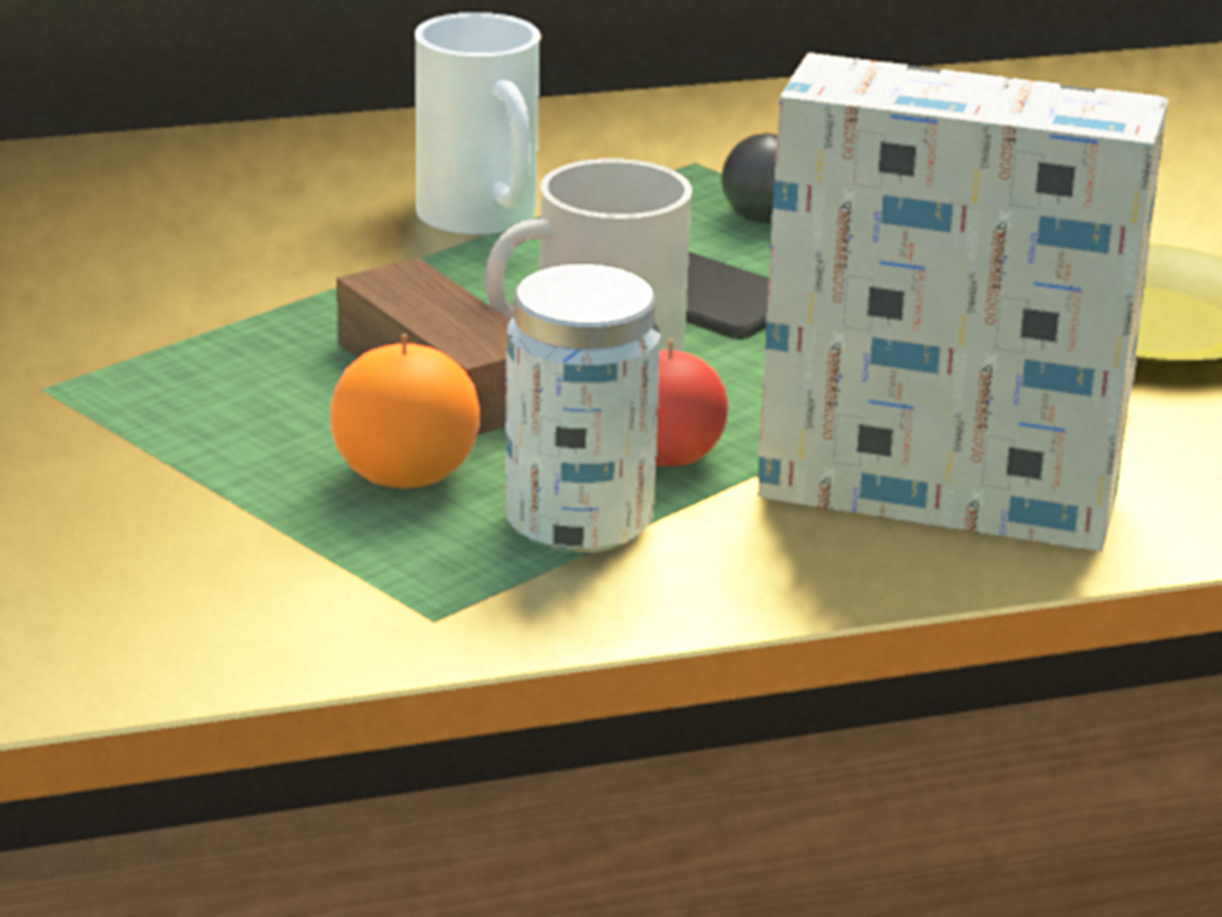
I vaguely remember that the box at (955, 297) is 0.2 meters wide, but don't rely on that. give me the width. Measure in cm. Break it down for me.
Depth ~ 135.4 cm
Opposite edges: (770, 279), (1138, 325)
Size in the image = sqrt((1138 - 770)**2 + (325 - 279)**2) = 371 px
Focal length ~ 2890 px
Physical size = depth * size in the image / focal length = 135.4 * 371 / 2890 = 17.4 cm
